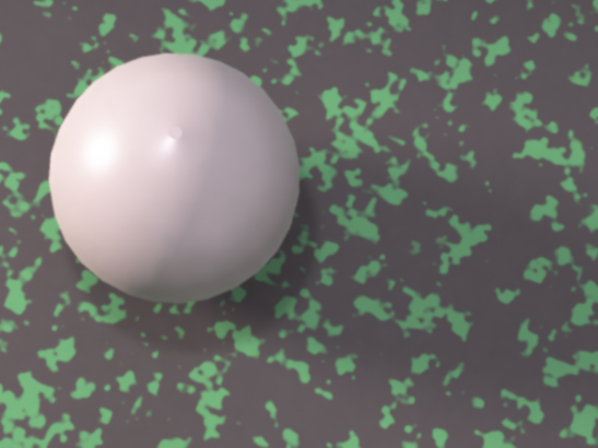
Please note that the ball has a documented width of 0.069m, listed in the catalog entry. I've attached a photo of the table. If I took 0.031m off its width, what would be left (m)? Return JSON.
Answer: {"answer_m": 0.038}
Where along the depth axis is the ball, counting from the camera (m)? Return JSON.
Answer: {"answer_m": 0.436}
